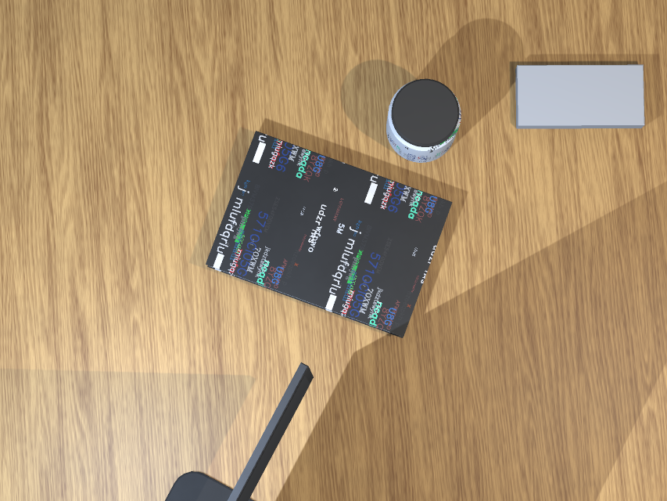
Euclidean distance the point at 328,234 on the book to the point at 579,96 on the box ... 0.34 metres
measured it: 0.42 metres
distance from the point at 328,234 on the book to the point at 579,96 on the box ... 0.42 metres
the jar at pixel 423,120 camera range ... 2.41 metres
